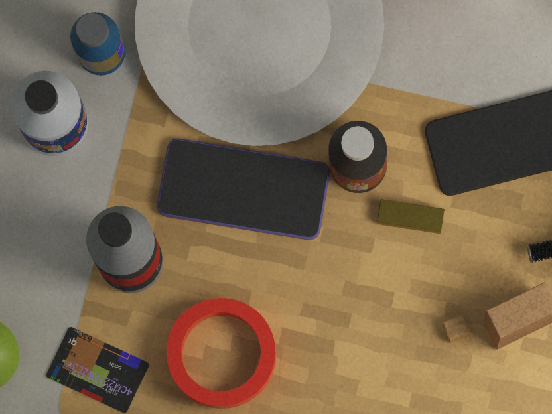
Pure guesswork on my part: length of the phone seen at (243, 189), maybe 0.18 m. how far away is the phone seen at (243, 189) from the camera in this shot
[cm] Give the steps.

Actual size ≈ 15.9 cm
Edge pixels: (162, 175), (324, 202)
Size in the image = √((324 - 162)² + (202 - 175)²) = 164 px
Focal length ≈ 3270 px
Distance = focal length · actual size / size in the image = 3270 · 15.9 / 164 = 317.0 cm
